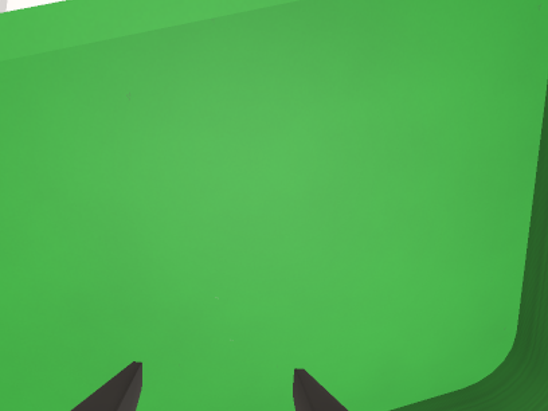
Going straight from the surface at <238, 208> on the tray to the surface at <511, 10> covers 10cm.
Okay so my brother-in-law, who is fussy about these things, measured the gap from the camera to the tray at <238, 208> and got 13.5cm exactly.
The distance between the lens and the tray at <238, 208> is 13.5cm.
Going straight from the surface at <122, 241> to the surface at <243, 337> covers 5.8cm.
